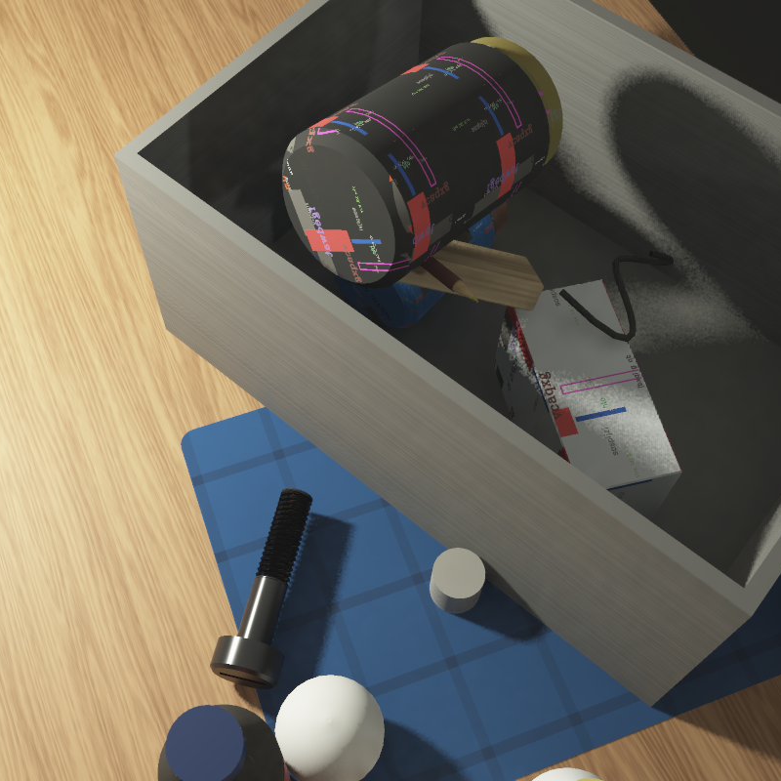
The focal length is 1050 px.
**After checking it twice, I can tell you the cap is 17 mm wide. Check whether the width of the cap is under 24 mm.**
Yep

